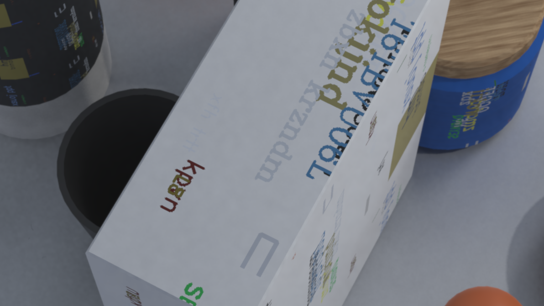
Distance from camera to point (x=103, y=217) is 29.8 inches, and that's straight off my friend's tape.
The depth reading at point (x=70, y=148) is 27.3 inches.
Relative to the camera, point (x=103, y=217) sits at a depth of 29.8 inches.
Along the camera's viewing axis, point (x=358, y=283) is 29.9 inches out.
